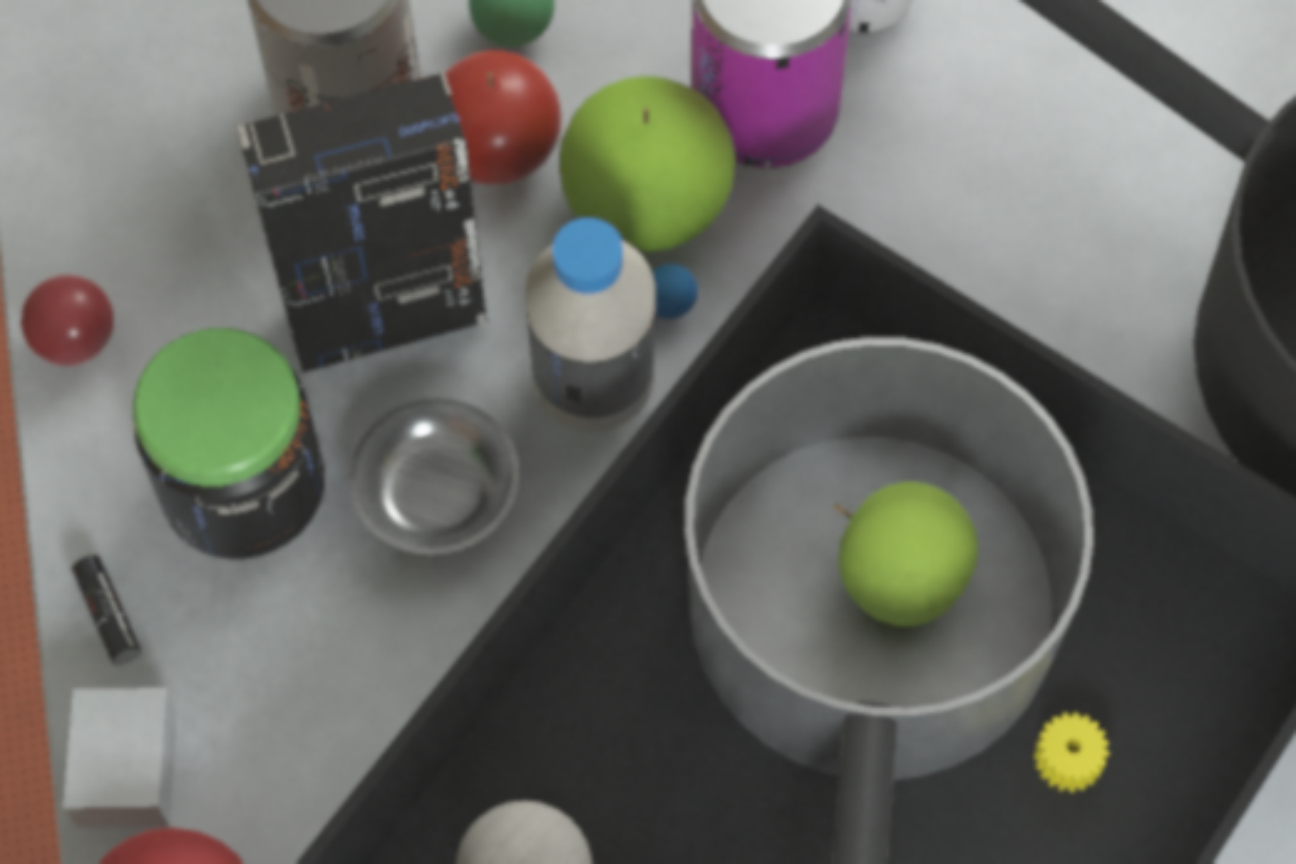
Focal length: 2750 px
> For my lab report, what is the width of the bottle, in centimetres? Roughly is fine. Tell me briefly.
About 6 centimeters.
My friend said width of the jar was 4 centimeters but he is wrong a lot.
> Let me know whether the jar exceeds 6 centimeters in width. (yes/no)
Yes.
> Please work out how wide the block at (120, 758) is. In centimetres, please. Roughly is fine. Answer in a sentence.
I'd estimate 4 centimeters.
